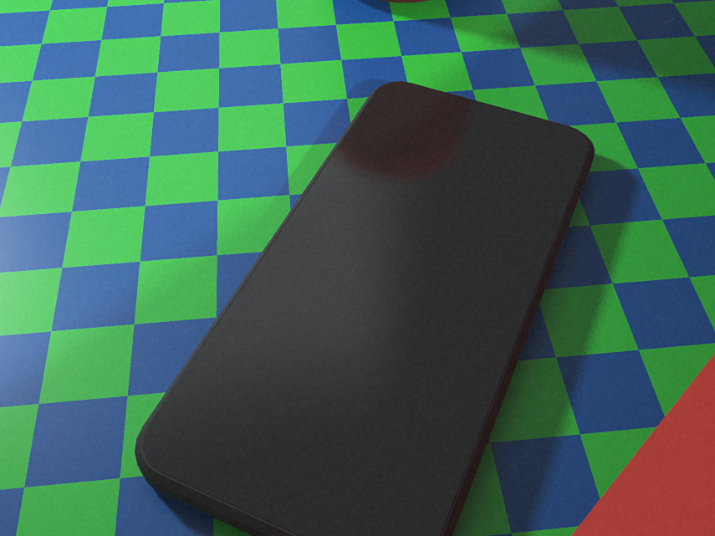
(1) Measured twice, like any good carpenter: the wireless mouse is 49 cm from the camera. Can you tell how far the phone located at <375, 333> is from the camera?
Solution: 18.3 cm
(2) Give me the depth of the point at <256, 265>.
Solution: 19.6 cm
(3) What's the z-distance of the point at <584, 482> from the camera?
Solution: 16.9 cm
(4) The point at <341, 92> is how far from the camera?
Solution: 25.1 cm
